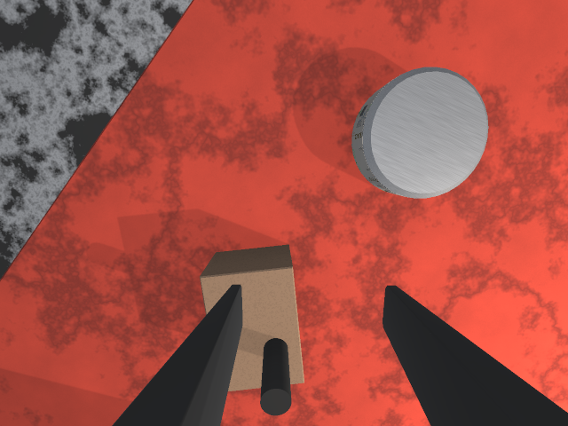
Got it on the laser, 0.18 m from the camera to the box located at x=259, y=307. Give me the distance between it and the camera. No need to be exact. 0.18 m
